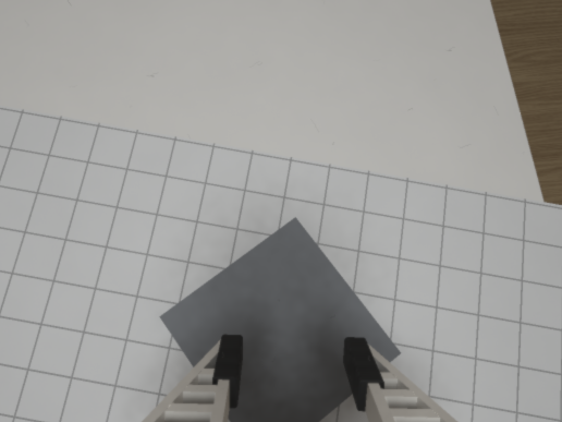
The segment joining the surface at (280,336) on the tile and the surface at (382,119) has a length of 157 millimetres.
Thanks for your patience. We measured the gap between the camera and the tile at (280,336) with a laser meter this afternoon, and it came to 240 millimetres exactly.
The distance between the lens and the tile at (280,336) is 240 millimetres.
